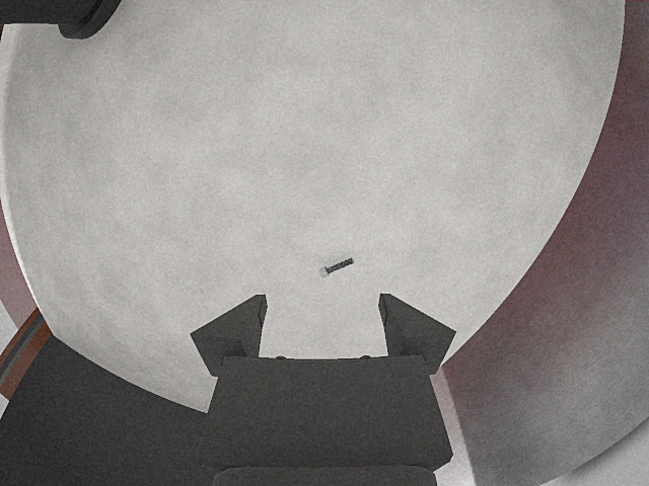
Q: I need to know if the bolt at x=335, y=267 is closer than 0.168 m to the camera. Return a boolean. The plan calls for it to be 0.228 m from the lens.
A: False
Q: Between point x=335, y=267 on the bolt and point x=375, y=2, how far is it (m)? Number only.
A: 0.22
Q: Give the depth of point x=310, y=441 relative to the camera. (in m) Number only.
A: 0.061
